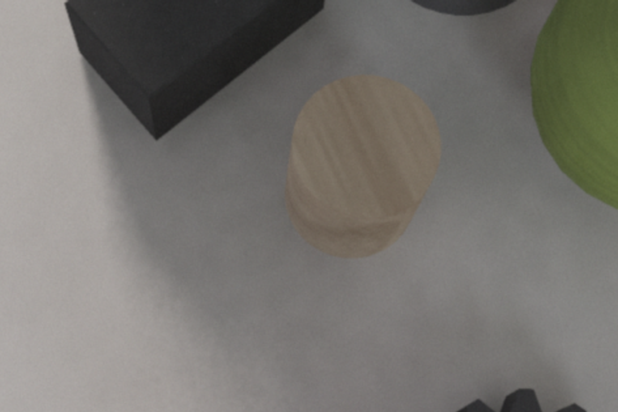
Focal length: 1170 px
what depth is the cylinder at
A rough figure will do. 31 cm
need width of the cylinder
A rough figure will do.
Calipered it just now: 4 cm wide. 4 cm
